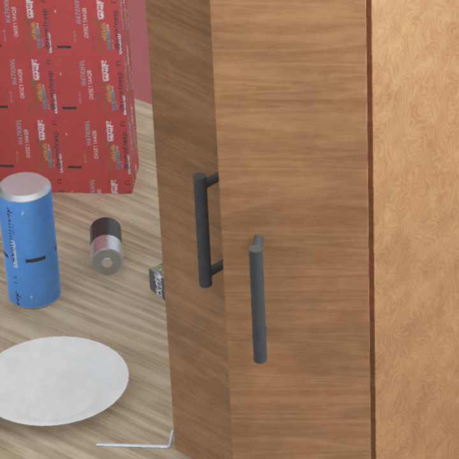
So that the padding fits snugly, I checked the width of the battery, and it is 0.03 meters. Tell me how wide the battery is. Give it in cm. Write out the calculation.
True size ≈ 3.0 cm (as stated)
No estimate is needed, so the answer is 3.0 cm.
